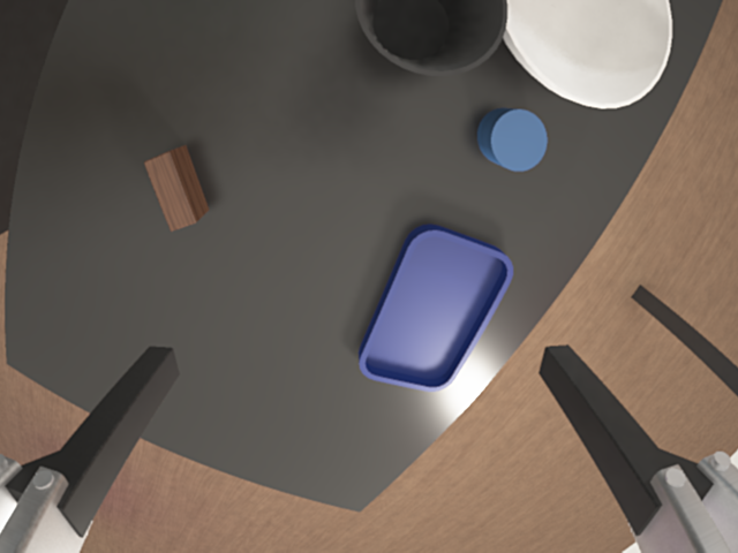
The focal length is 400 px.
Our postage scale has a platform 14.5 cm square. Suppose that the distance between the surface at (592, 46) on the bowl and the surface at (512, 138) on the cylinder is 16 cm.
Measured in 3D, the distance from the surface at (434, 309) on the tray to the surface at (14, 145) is 92.3 cm.
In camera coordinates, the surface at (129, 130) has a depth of 34.2 cm.
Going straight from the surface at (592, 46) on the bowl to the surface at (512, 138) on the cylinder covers 16 cm.
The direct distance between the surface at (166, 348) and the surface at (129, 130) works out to 33 cm.
